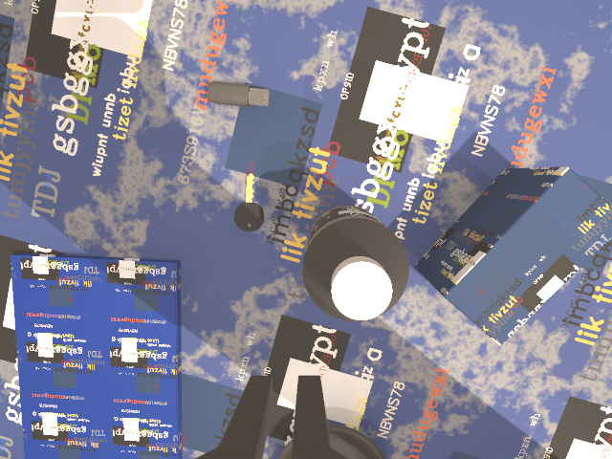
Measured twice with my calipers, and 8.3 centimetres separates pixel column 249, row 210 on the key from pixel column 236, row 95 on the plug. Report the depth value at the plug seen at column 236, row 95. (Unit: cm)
It's 27.5 centimetres away.
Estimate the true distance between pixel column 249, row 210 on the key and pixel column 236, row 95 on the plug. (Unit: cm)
The stated value is 8.3 centimetres.
